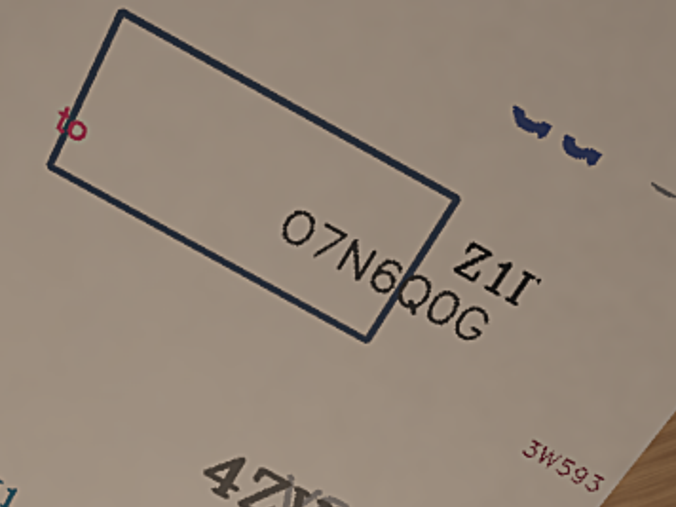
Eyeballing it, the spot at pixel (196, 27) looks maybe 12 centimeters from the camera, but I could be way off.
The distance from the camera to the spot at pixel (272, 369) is 23.1 centimeters.
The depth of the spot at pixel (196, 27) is 20.4 centimeters.
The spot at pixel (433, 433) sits 23.4 centimeters from the camera.
